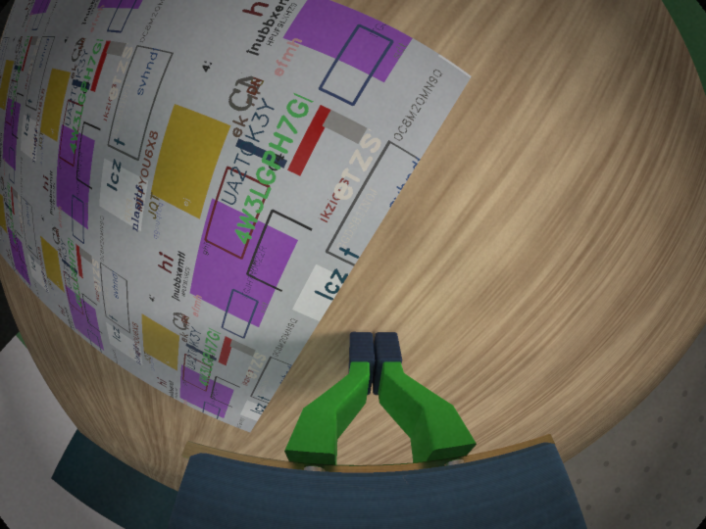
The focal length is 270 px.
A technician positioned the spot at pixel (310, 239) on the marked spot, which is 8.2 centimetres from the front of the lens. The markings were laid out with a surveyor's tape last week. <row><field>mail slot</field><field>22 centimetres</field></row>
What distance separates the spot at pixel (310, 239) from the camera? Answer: 8.2 centimetres
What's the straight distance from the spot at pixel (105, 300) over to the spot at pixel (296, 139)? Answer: about 12.8 centimetres
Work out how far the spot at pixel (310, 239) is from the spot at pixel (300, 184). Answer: about 1.7 centimetres
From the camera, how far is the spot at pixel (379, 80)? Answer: about 6 centimetres
